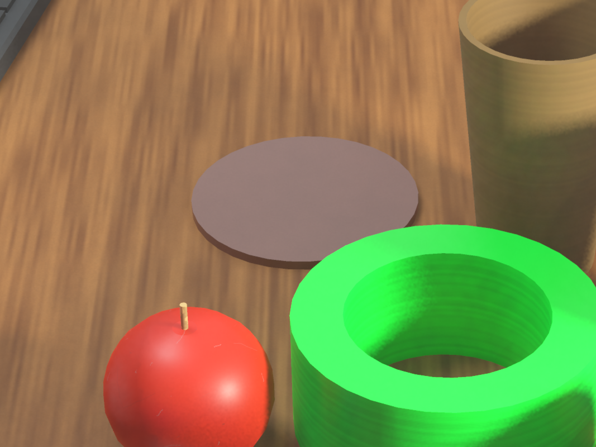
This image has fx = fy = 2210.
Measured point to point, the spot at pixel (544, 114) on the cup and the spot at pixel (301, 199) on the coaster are 0.144 m apart.
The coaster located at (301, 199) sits 0.947 m from the camera.
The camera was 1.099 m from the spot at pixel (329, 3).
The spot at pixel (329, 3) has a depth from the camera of 1.099 m.
